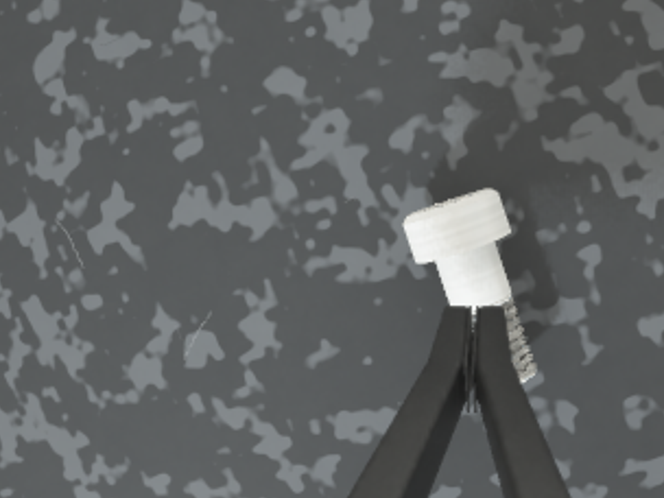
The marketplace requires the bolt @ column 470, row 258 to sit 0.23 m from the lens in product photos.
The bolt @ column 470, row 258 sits 0.174 m from the camera.
